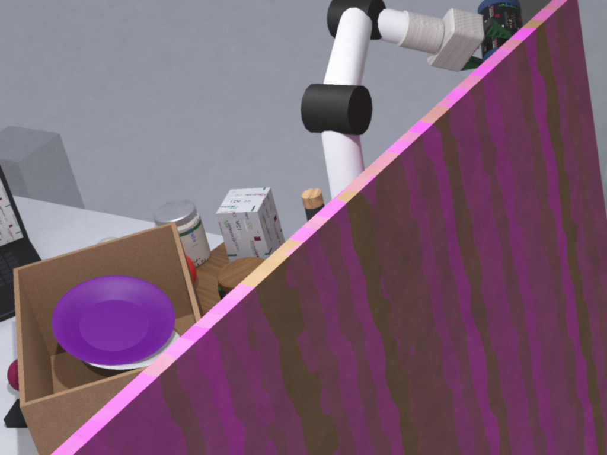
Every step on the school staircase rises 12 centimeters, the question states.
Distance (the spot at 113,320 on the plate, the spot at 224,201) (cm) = 25
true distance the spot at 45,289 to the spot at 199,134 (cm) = 239
